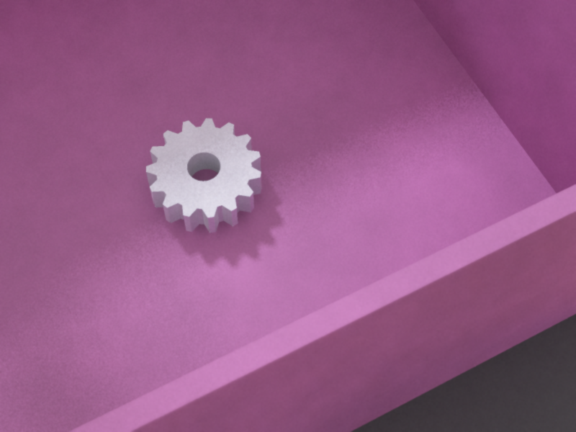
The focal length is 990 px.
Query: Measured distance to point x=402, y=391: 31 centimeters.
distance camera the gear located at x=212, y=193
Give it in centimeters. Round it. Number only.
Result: 35
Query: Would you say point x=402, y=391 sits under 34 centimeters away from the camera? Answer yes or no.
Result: Yes
